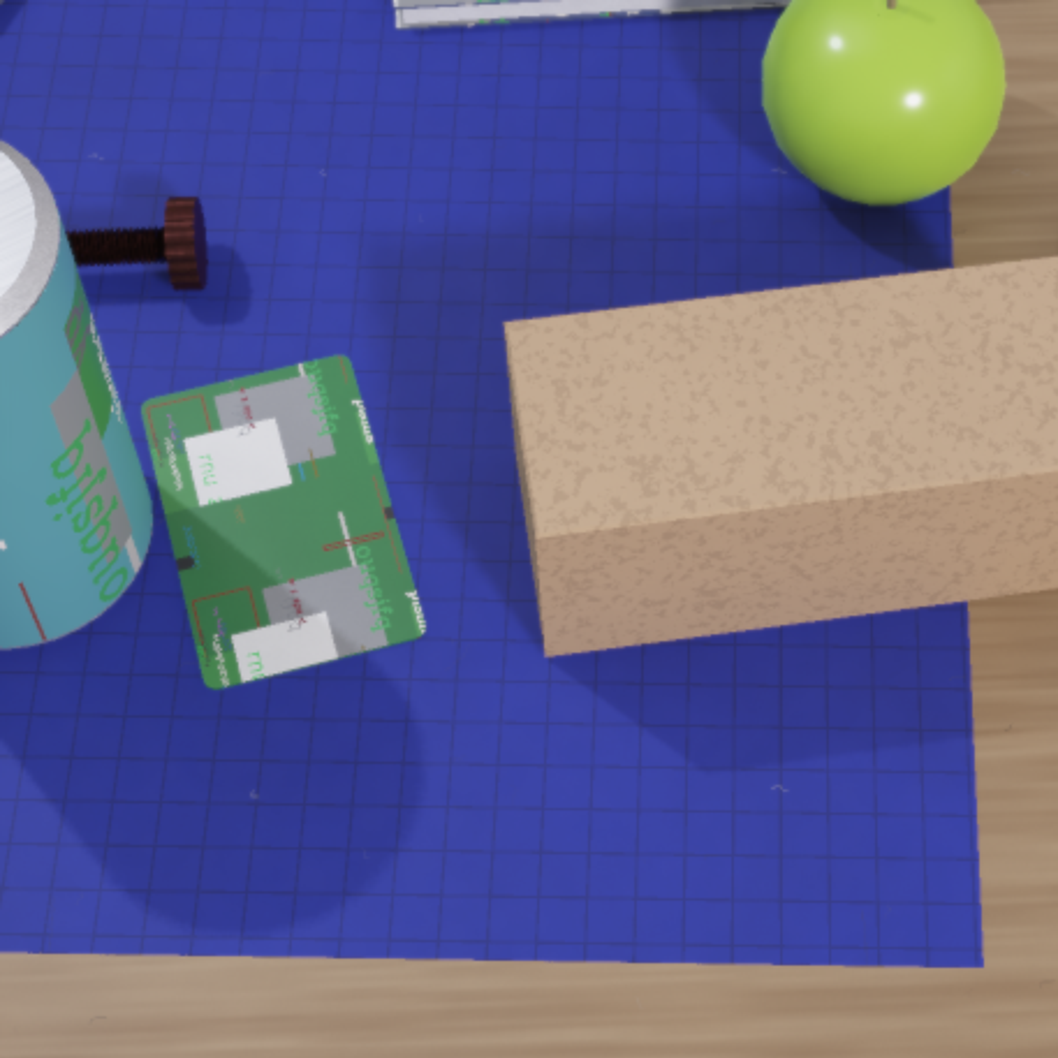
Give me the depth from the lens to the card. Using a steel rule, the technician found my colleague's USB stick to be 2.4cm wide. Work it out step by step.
True span ≈ 5.3 cm
Opposite edges: (175, 546), (388, 493)
Span in the image = √((388 - 175)² + (546 - 493)²) = 219 px
Focal length ≈ 2600 px
Depth = focal length · true span / span in the image = 2600 · 5.3 / 219 = 62.9 cm
